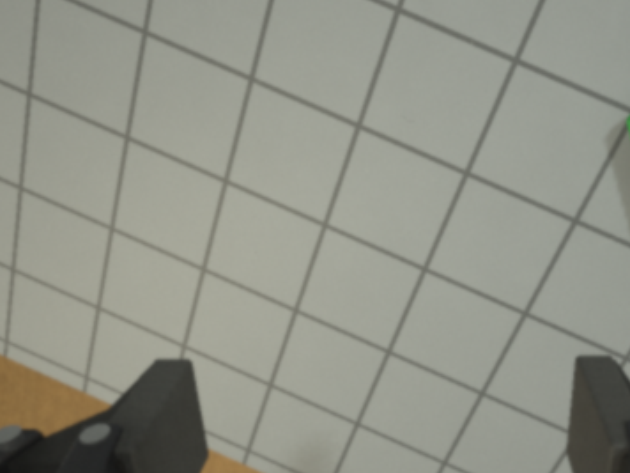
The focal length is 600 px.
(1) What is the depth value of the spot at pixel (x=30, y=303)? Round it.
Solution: 34 cm from the camera.
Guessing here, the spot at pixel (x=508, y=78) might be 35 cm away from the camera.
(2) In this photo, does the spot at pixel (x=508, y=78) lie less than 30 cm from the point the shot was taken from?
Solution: Yes.
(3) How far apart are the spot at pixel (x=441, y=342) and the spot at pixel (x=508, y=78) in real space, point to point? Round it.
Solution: Approximately 12 cm.
